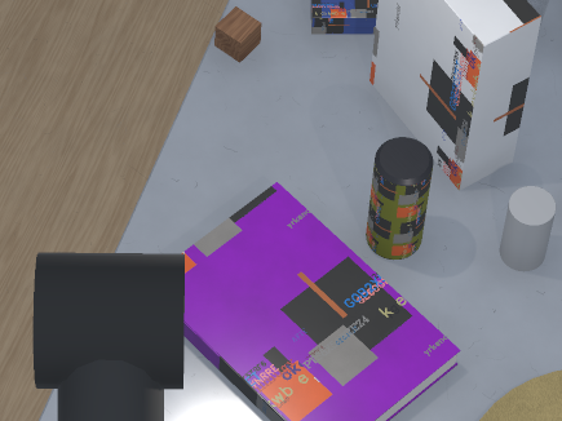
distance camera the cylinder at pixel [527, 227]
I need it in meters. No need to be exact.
2.3 meters

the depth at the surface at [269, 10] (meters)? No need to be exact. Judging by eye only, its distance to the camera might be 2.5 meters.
2.6 meters

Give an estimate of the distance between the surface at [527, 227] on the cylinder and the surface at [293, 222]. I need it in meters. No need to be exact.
0.2 meters

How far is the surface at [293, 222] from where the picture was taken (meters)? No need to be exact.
2.4 meters

